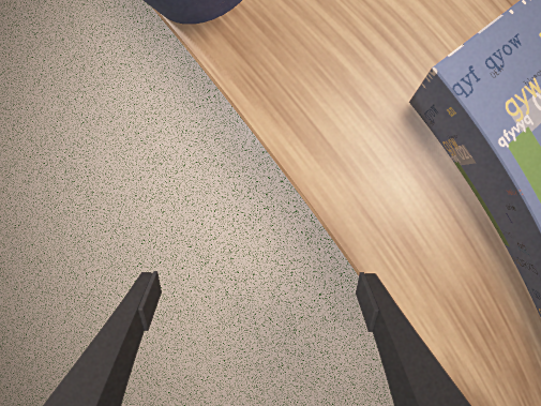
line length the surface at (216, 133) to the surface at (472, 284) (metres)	0.84
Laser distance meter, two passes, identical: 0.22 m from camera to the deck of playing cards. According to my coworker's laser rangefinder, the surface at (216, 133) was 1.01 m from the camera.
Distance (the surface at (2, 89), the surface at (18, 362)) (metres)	1.43
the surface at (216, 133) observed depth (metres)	1.01
